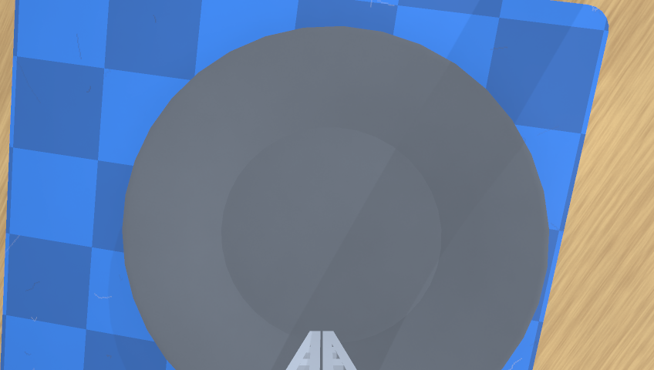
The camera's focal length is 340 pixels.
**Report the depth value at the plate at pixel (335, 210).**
Maybe 18.8 cm.

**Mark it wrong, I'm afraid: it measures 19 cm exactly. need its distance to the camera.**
From what you told me, 19 cm.

